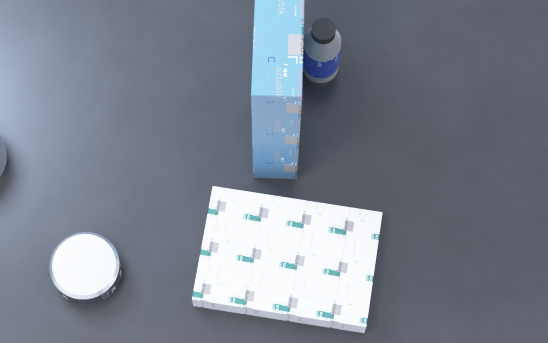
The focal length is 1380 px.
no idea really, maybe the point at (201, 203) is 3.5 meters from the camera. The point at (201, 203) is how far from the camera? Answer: Maybe 1.74 meters.
